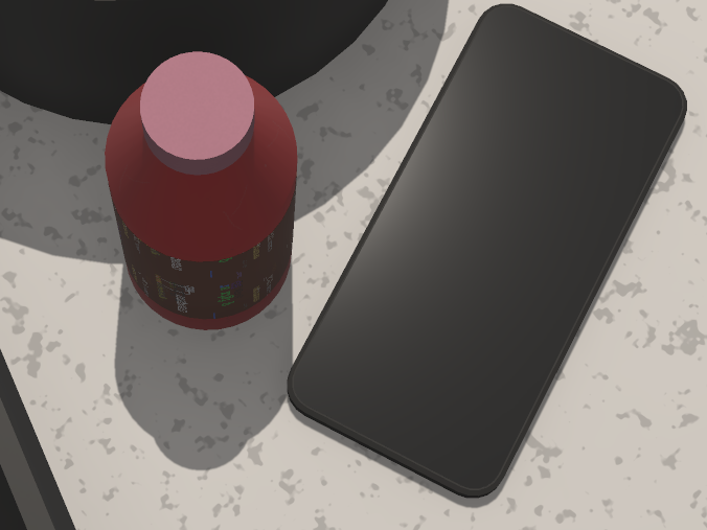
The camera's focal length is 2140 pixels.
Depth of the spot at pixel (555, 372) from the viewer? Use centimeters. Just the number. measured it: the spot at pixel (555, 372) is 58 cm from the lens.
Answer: 58
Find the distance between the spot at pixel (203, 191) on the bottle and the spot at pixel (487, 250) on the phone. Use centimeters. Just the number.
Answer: 12
